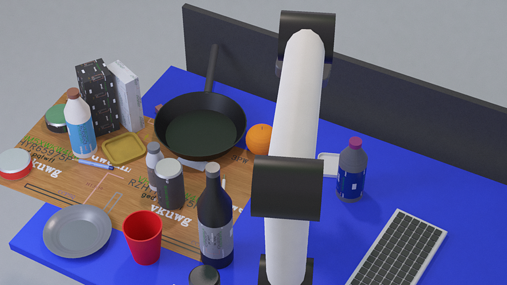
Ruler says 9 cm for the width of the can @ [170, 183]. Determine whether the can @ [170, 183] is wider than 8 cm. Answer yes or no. Yes
